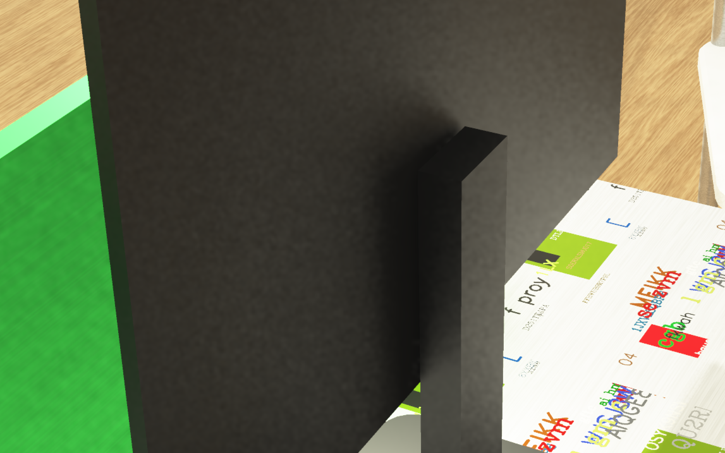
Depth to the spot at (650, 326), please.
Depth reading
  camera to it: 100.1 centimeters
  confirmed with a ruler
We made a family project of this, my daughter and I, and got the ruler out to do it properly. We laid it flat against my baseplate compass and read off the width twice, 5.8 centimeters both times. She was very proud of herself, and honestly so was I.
The z-distance from the camera to the spot at (650, 326) is 100.1 centimeters.
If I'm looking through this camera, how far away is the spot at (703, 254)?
Relative to the camera, the spot at (703, 254) sits at a depth of 106.7 centimeters.
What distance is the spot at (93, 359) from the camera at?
The spot at (93, 359) sits 82 centimeters from the camera.
